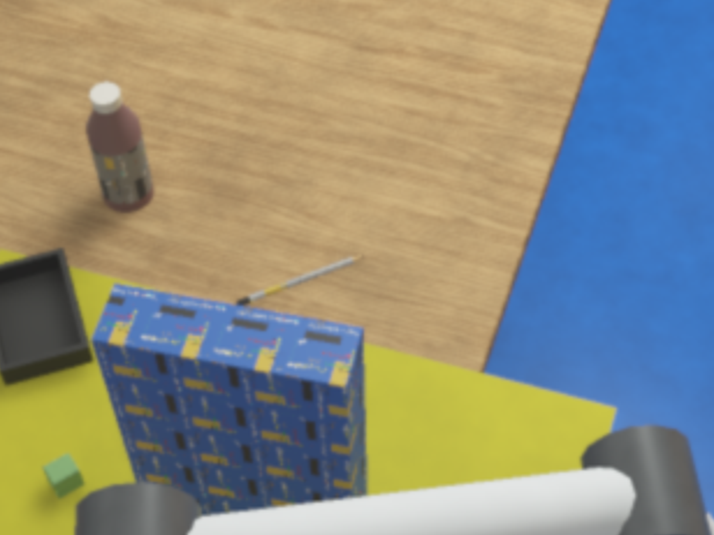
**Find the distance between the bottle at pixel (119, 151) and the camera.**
approx. 140.4 centimeters

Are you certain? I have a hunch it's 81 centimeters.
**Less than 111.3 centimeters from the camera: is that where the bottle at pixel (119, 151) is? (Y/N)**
N

